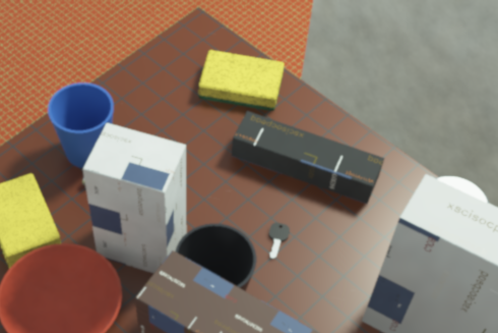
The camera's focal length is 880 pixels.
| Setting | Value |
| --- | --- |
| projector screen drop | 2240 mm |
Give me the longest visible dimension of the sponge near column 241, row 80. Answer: around 99 mm
